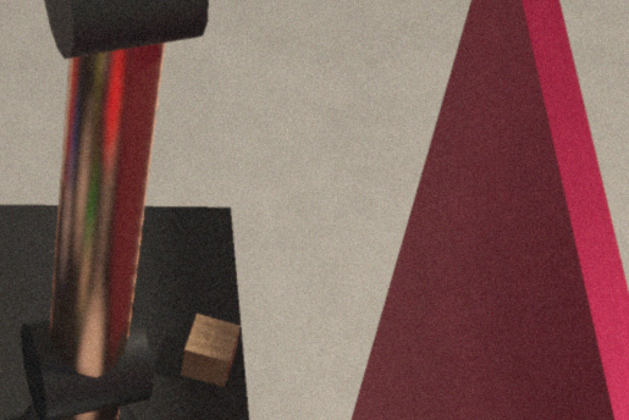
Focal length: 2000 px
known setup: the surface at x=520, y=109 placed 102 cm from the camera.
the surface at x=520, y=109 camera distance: 102 cm.
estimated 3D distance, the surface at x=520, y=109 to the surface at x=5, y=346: 34 cm.
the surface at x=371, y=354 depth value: 139 cm.
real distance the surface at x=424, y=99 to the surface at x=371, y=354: 93 cm.
